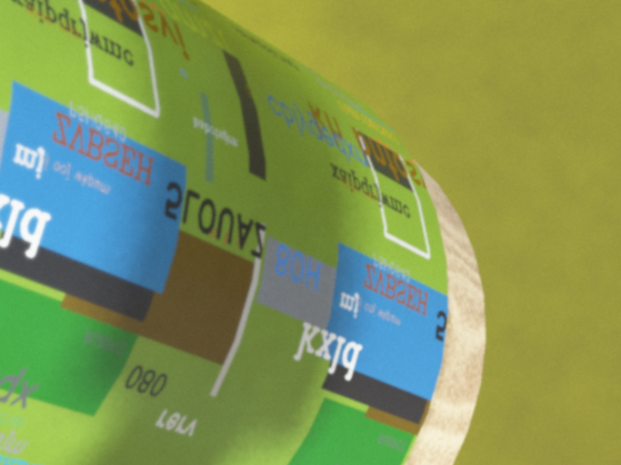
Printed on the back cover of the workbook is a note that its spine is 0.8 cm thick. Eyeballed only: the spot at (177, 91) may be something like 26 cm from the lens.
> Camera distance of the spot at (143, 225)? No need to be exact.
20 cm.
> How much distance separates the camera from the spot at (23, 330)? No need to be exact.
19 cm.
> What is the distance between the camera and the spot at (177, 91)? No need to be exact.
21 cm.
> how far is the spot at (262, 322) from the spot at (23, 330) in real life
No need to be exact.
4 cm.
